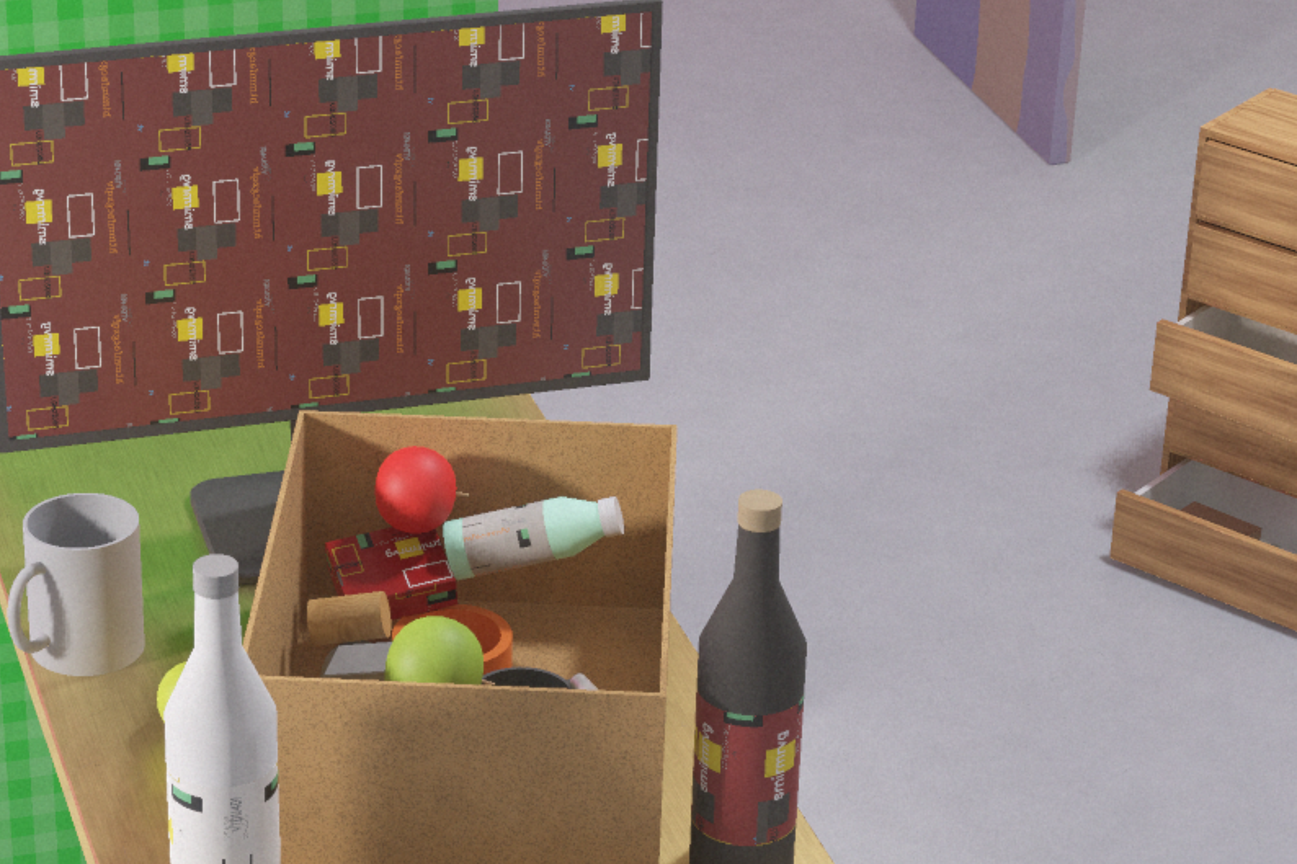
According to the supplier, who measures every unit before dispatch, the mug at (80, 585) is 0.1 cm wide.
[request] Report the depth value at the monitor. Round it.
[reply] 2.9m.
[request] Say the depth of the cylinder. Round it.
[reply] 2.7m.
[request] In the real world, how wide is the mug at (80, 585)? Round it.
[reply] I think there's been a mix-up: it looks like 0.1m, not 0.1 cm.
